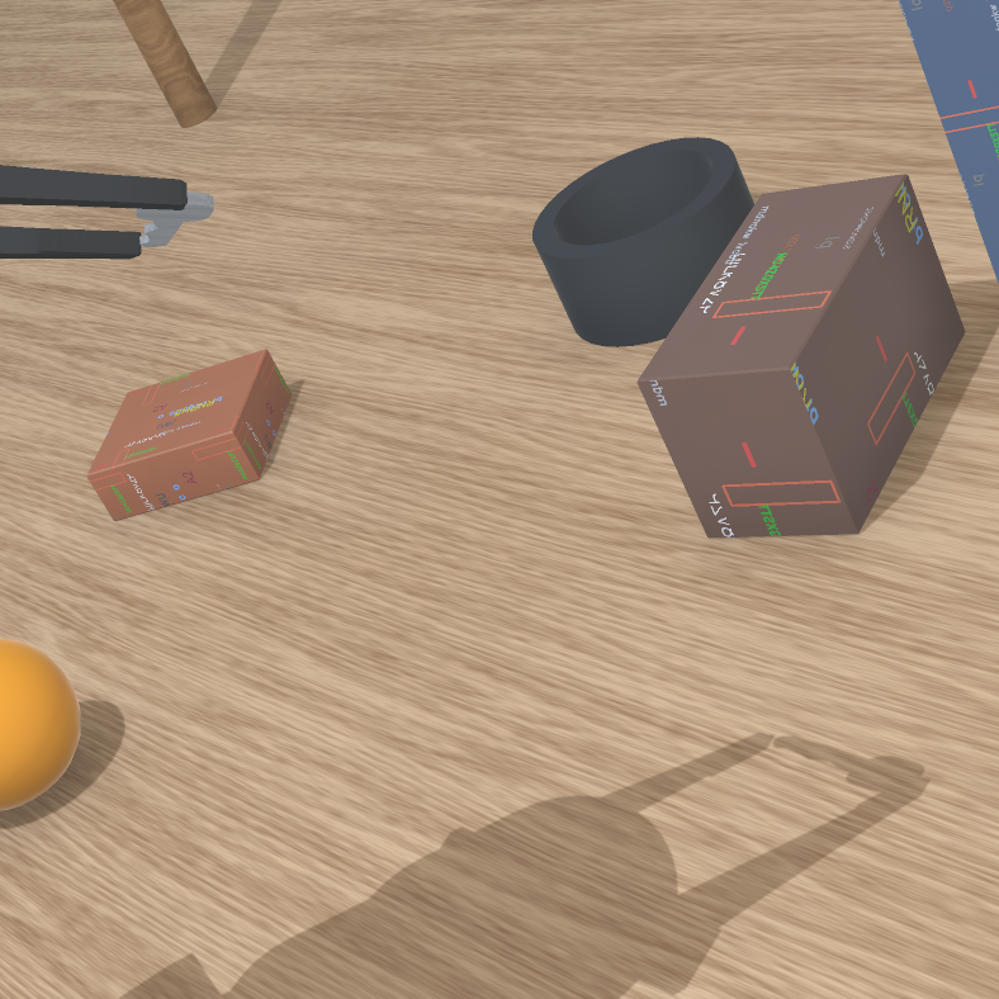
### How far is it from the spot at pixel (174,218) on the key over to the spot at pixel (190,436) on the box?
50.4 centimetres

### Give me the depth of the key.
55 centimetres

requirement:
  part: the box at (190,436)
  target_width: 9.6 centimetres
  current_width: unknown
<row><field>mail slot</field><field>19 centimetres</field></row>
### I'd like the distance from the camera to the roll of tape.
96.7 centimetres

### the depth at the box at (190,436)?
105.3 centimetres

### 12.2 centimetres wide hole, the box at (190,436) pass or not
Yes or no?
Yes

